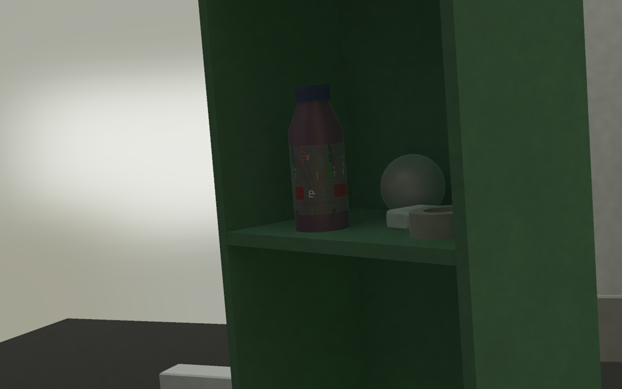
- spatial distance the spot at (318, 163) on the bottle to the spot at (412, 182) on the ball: 8.2 cm.
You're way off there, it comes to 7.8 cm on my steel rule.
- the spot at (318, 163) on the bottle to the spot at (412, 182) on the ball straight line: 7.8 cm.
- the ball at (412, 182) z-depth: 78.4 cm.
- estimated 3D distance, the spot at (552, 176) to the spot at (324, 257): 26.6 cm.
